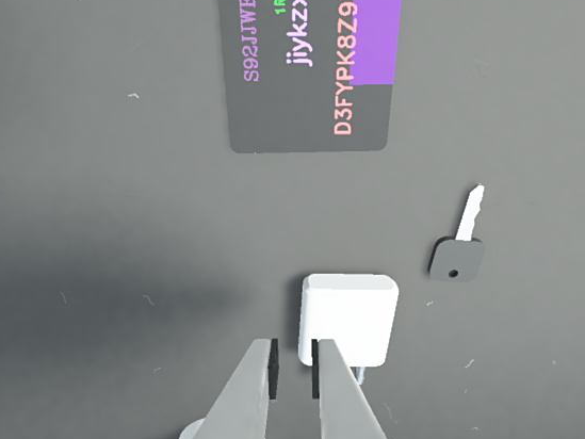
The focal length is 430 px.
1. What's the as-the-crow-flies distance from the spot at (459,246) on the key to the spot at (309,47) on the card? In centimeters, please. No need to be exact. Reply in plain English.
Roughly 9 cm in a straight line.
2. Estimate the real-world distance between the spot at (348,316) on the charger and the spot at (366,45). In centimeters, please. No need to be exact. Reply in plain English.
Just about 10 cm.
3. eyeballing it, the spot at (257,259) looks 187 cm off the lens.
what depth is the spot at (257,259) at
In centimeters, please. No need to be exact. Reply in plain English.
It's 17 cm away.
